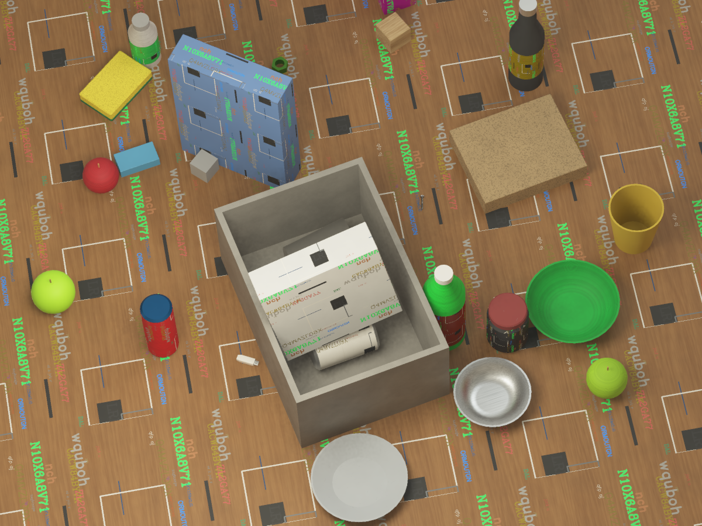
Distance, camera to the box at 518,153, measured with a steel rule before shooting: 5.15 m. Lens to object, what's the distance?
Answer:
5.15 m.
